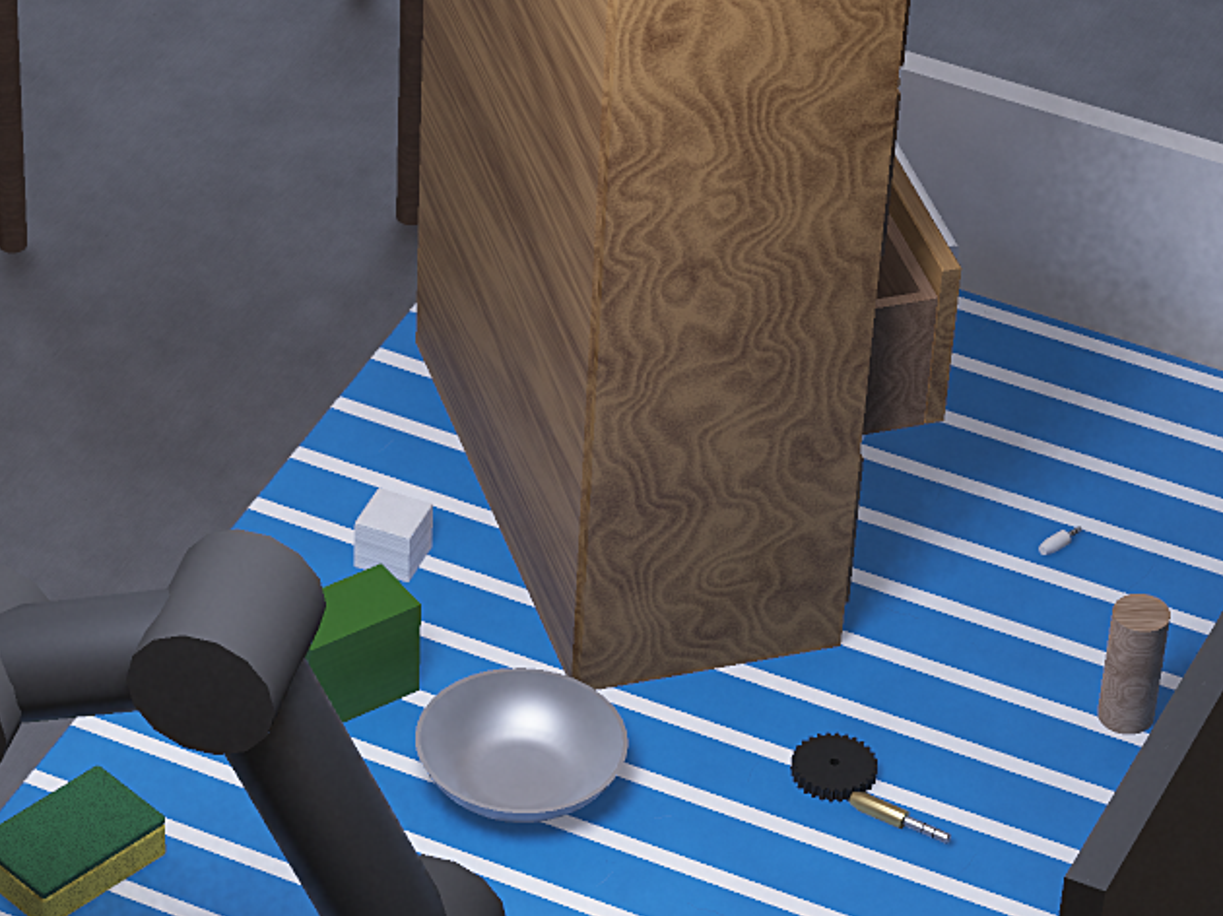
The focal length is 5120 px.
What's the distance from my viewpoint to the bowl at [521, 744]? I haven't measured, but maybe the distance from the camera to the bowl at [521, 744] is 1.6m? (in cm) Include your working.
True size ≈ 12.6 cm
Edge pixels: (416, 745), (626, 745)
Size in the image = 626 - 416 = 210 px
Distance = focal length · true size / size in the image = 5120 · 12.6 / 210 = 307.2 cm
